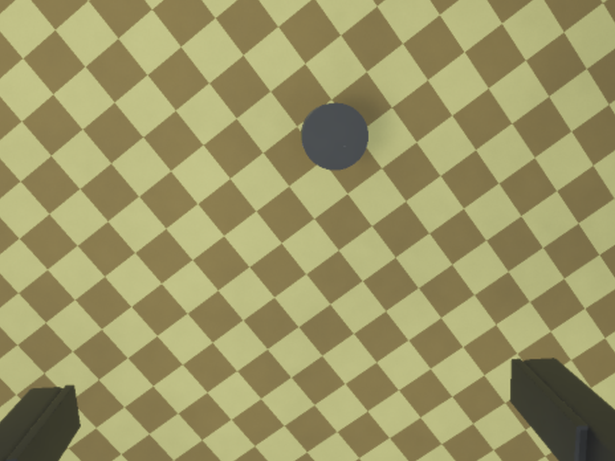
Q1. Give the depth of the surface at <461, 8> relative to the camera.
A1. roughly 23.2 cm

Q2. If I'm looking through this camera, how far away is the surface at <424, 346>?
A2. roughly 26.7 cm

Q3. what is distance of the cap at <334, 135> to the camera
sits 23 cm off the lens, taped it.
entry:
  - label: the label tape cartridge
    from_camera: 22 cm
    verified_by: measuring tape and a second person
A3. 23 cm

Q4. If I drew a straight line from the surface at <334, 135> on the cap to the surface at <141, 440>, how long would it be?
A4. roughly 19.1 cm

